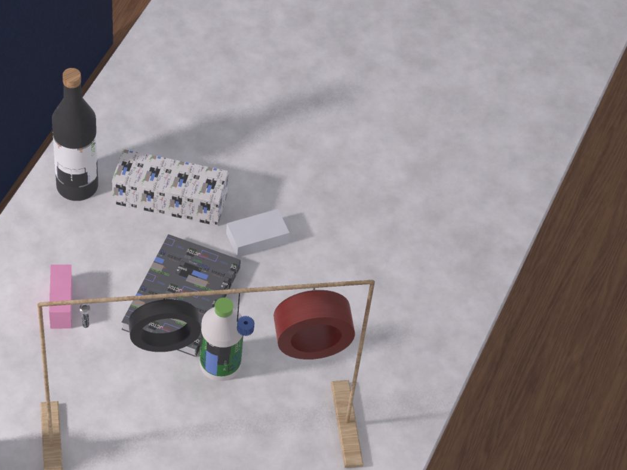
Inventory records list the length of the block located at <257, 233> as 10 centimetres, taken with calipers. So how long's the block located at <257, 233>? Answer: 10 centimetres.
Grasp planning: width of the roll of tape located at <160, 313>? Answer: 10 centimetres
